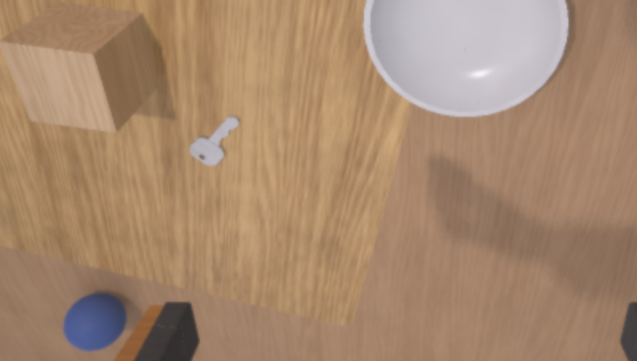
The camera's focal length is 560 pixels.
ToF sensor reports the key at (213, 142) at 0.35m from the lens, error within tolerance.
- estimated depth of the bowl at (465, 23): 0.26m
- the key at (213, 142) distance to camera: 0.35m
